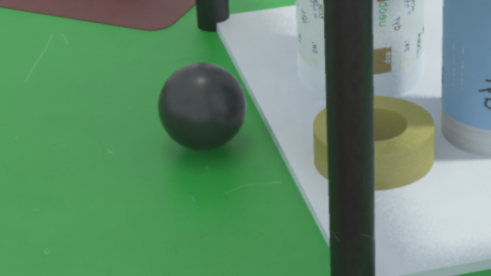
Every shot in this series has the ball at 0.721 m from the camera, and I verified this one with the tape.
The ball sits 0.721 m from the camera.
